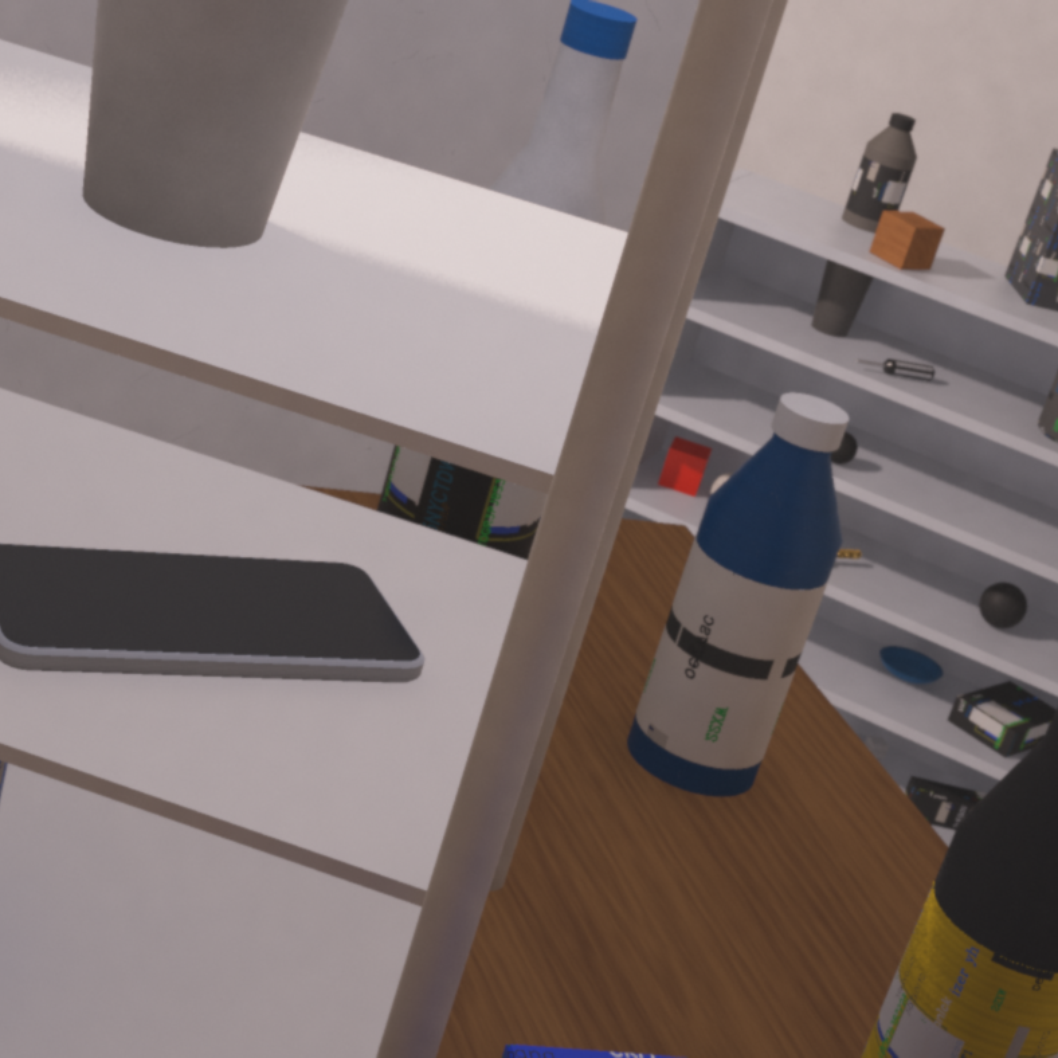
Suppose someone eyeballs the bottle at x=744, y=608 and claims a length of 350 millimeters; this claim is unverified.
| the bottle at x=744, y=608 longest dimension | 184 millimeters |
